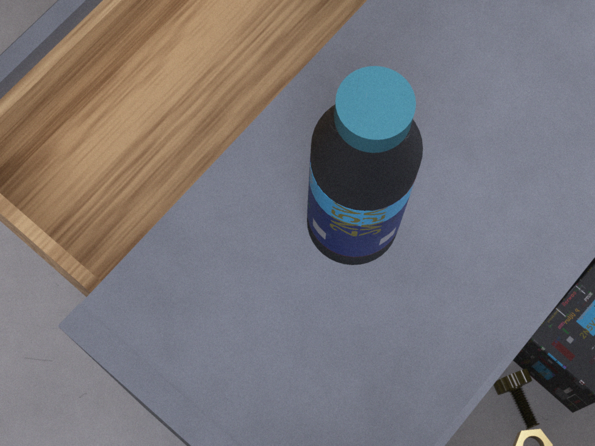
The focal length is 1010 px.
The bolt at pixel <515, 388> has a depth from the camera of 31 in.
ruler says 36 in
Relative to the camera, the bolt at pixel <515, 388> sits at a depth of 36 in.
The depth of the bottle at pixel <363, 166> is 18 in.
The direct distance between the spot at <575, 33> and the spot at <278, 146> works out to 8 in.
